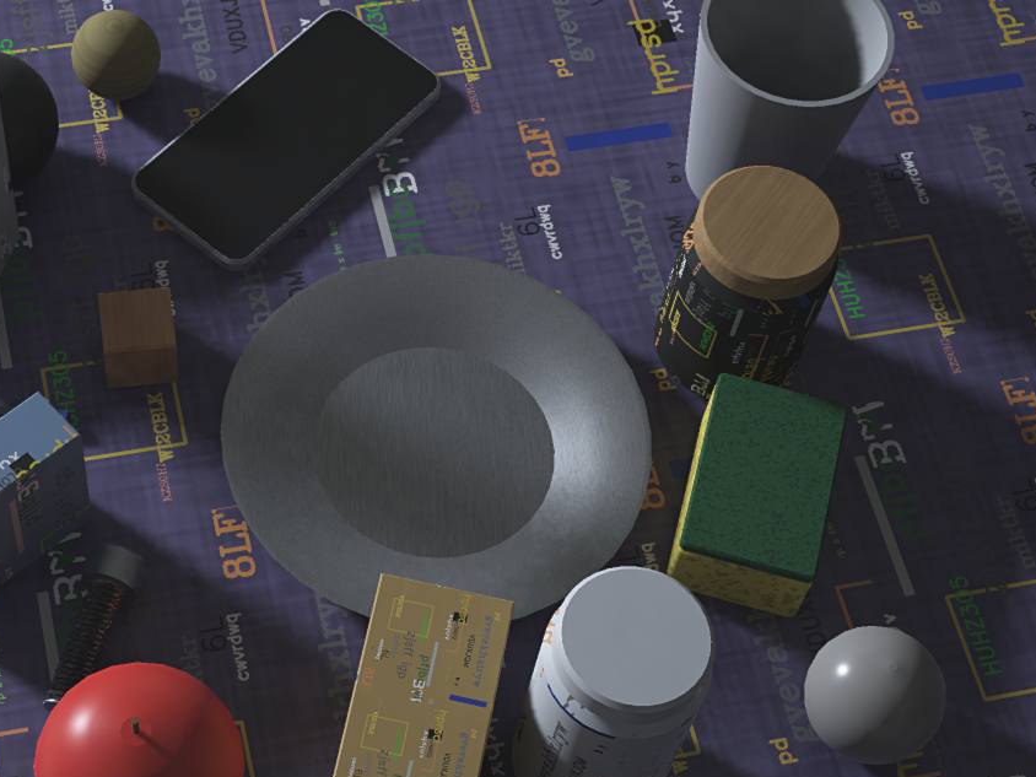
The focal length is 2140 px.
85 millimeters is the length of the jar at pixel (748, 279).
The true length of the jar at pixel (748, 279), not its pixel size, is 85 millimeters.
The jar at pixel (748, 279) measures 58 millimeters across.
